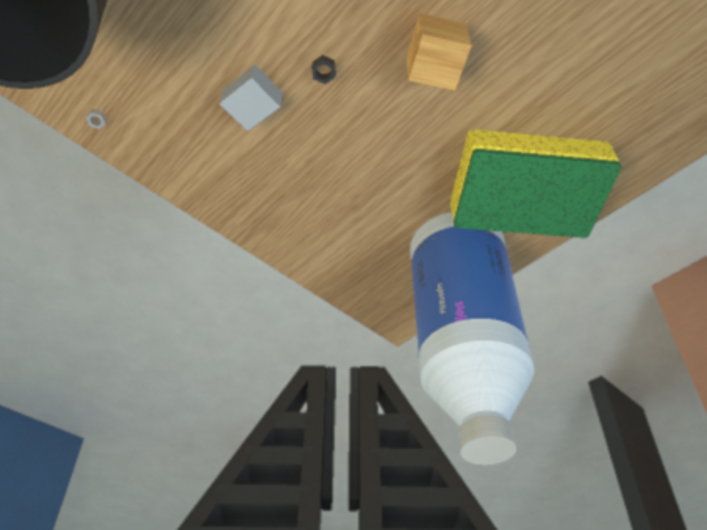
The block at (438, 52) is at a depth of 0.338 meters.
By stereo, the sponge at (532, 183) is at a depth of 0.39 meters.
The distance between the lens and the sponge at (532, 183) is 0.39 meters.
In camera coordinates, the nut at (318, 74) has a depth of 0.368 meters.
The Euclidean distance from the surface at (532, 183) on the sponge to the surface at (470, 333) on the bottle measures 0.1 meters.
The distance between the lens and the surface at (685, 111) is 0.386 meters.
